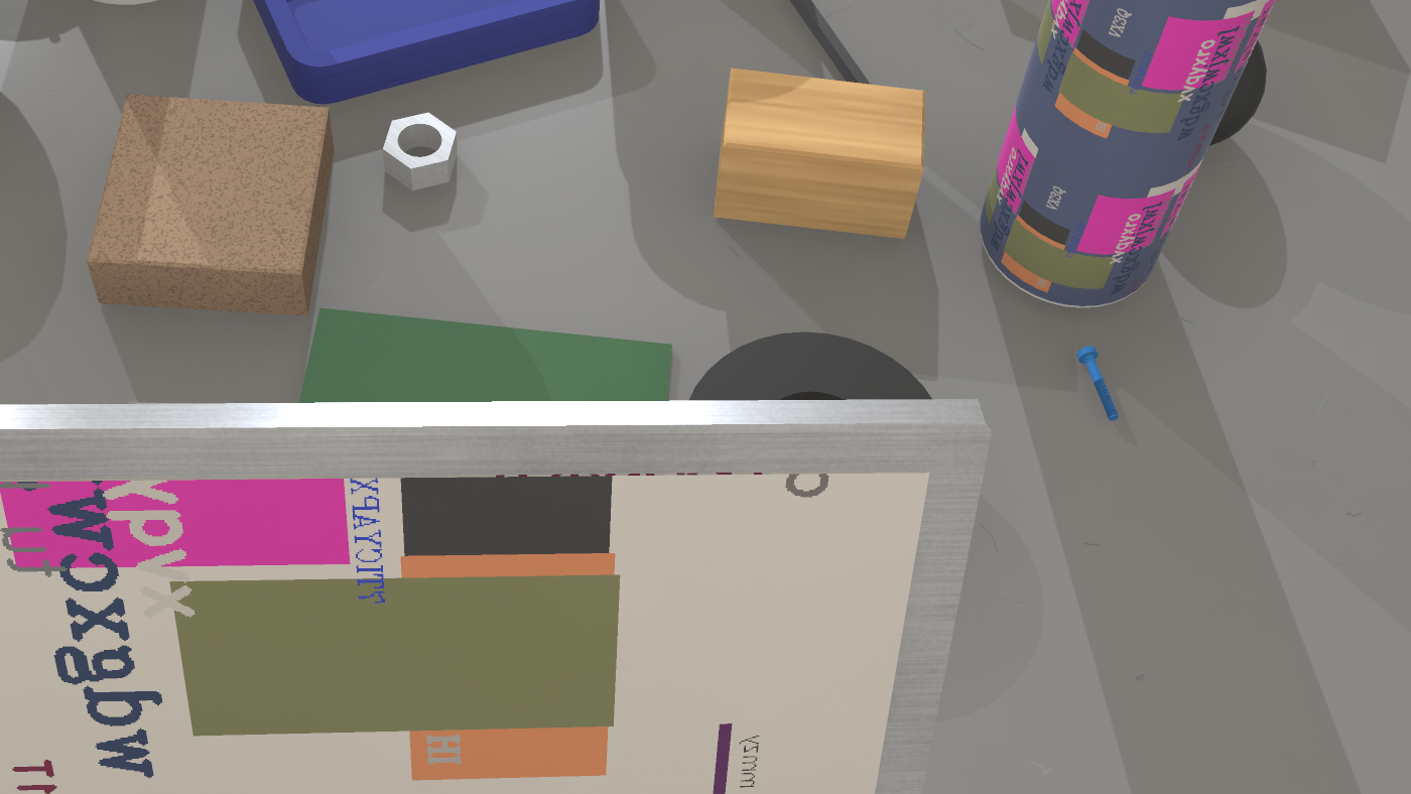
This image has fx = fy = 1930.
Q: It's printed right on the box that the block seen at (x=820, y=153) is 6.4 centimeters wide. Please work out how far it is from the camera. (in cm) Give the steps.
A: True size ≈ 6.4 cm (from the question)
Endpoints: (720, 142), (924, 165)
Size in pixels = √((924 − 720)² + (165 − 142)²) = 205 px
Distance from the camera = focal length × true size / size in pixels = 1930 × 6.4 / 205 = 60.3 cm
